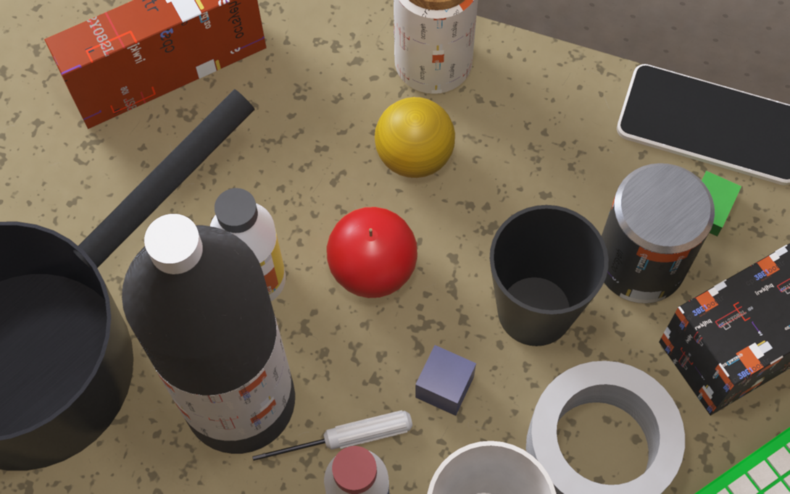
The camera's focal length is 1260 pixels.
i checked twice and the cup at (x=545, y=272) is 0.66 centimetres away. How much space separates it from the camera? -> That 0.66 centimetres doesn't fit this picture. I'd estimate 101 centimetres.
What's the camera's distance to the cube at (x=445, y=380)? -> 96 centimetres
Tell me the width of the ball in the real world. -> 6 centimetres
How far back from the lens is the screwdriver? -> 96 centimetres
